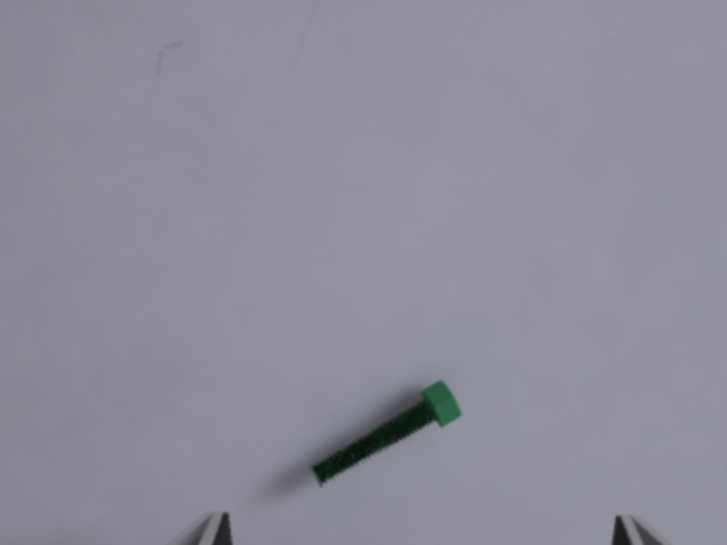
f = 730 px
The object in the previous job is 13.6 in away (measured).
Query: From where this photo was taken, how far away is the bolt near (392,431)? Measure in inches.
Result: around 6.3 in
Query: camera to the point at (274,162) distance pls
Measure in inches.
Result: around 5.9 in
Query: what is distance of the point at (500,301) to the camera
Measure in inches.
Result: around 6.7 in
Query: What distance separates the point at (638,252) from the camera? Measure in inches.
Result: around 7 in
